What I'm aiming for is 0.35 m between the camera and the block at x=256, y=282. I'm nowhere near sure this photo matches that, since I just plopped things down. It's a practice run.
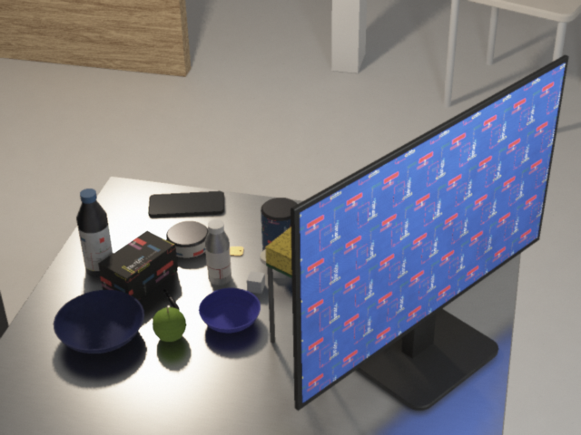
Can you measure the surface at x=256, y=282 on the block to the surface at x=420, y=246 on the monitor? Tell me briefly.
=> Straight line: 0.41 m.
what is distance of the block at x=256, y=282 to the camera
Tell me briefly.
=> The camera is 1.89 m from the block at x=256, y=282.
